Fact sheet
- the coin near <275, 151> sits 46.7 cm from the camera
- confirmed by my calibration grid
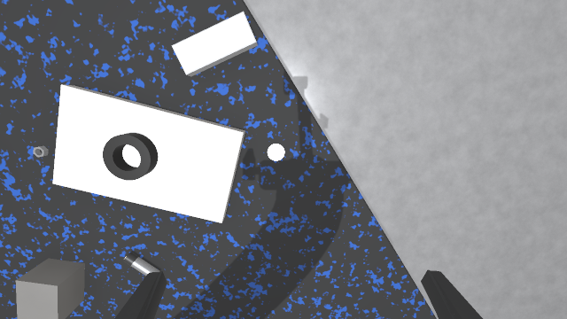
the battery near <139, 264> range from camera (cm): 49.3
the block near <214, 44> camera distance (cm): 40.1
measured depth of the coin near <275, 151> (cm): 46.7
